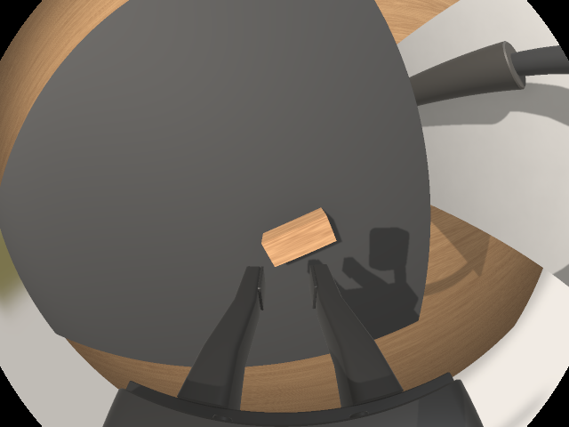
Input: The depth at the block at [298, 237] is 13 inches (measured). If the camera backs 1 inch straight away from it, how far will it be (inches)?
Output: 14 inches
